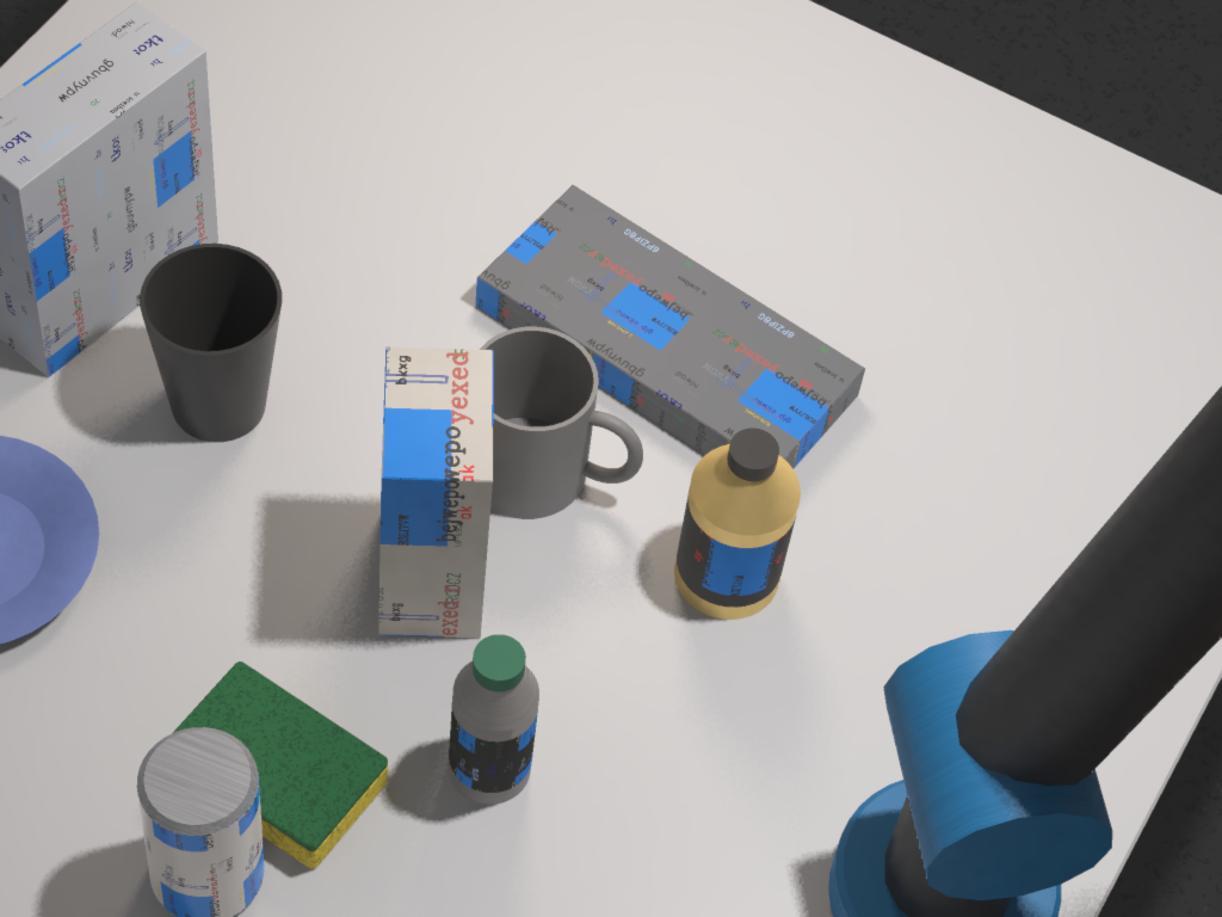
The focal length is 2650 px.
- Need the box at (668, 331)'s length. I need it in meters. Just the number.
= 0.25
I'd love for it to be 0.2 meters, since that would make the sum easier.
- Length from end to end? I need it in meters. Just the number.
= 0.25
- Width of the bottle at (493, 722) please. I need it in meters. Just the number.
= 0.05
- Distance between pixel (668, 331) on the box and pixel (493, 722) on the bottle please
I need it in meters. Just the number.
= 0.36
